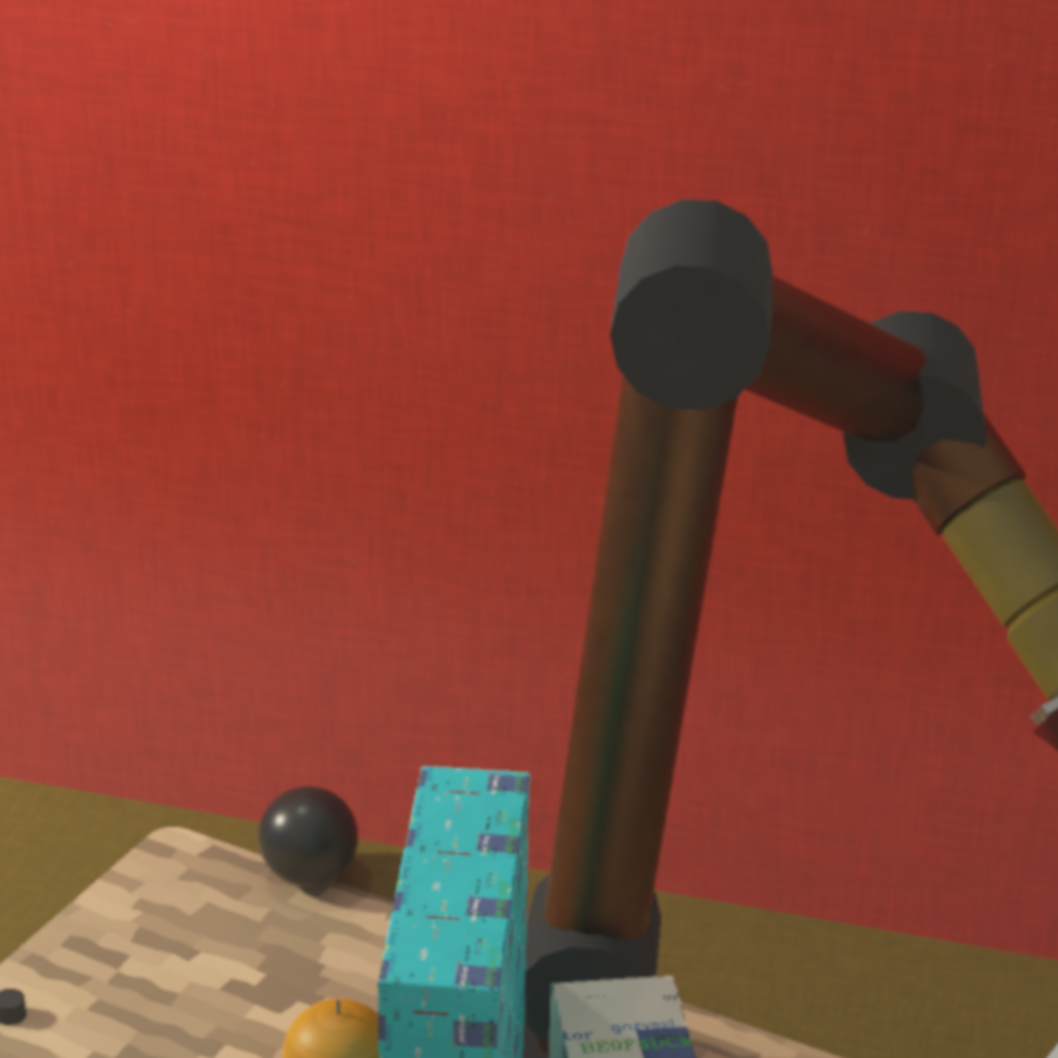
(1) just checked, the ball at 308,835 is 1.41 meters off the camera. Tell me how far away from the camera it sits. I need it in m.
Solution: 1.41
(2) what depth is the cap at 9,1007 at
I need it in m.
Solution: 1.34
